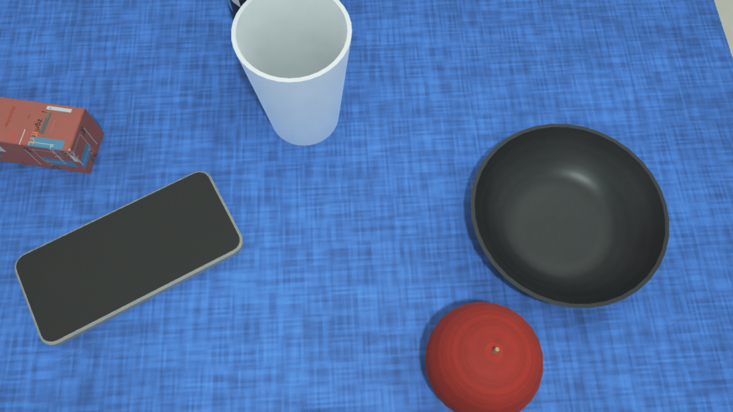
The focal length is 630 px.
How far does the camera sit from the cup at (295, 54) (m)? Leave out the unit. 0.508
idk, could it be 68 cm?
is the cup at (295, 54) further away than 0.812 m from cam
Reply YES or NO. NO
